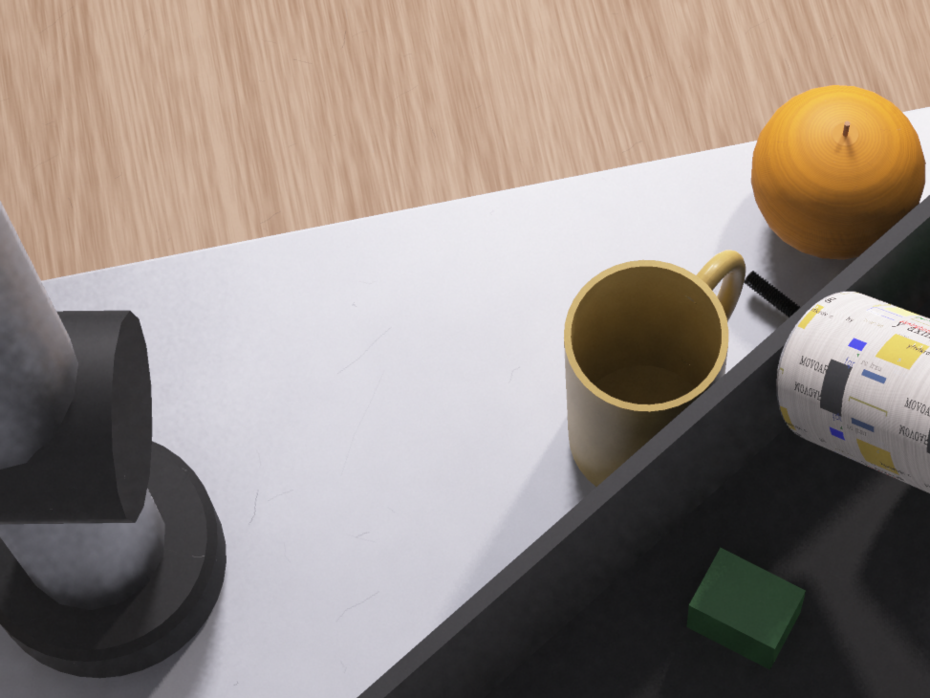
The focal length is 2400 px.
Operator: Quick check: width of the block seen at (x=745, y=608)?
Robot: About 0.044 metres.
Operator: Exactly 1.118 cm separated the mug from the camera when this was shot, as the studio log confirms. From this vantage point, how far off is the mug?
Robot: That 1.118 cm doesn't fit this picture. I'd estimate 1.118 metres.
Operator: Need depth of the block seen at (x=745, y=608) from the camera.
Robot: About 1.053 metres.
